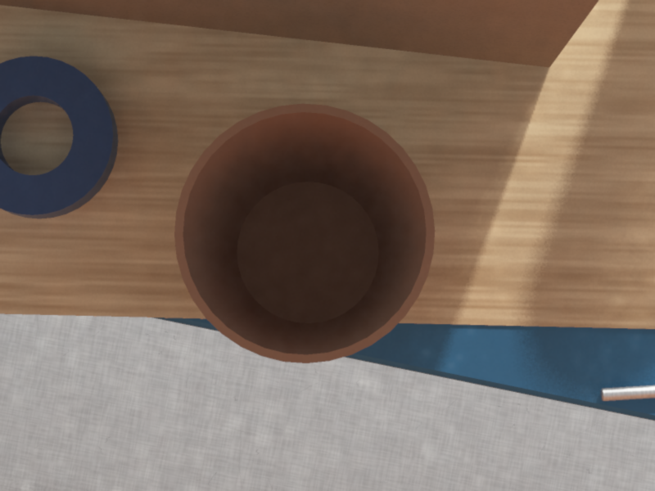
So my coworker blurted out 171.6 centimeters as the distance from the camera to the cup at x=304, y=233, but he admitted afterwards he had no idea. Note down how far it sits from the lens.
78.3 centimeters.
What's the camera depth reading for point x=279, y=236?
78.3 centimeters.
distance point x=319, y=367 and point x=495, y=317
71.4 centimeters.
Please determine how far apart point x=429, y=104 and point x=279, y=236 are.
8.2 centimeters.
